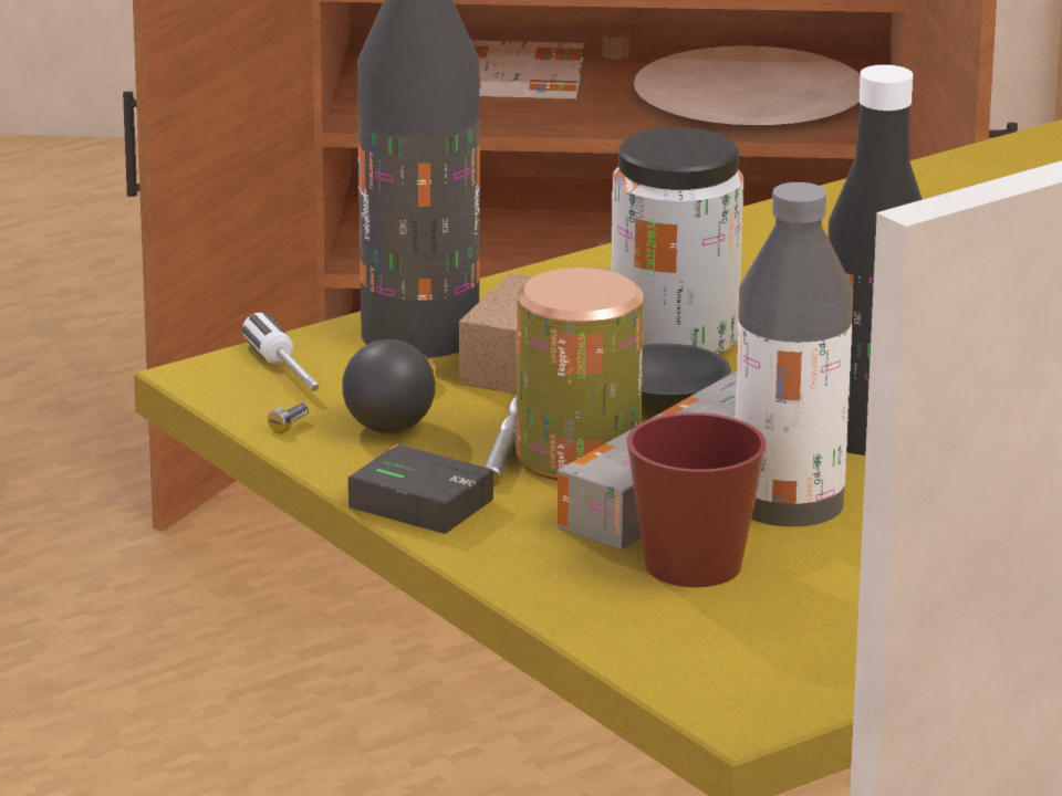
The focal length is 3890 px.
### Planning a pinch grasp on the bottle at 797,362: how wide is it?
0.06 metres

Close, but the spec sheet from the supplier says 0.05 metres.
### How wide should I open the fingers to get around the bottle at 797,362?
0.05 metres

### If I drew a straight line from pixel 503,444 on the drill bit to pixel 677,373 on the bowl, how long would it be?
0.13 metres

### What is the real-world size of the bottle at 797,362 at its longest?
0.16 metres

